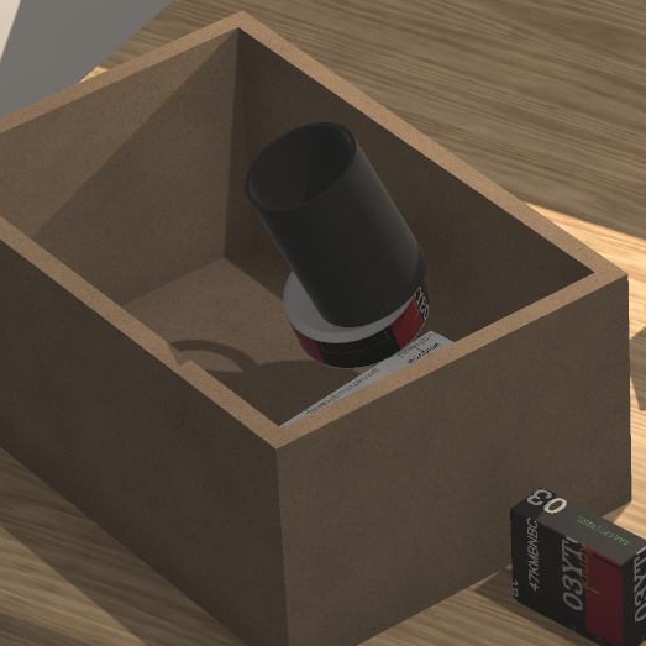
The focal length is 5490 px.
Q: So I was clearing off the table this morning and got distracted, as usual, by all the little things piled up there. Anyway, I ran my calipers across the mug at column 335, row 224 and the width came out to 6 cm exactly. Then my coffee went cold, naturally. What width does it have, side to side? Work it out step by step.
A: True size = 6.0 cm, as given
So the width is 6.0 cm.
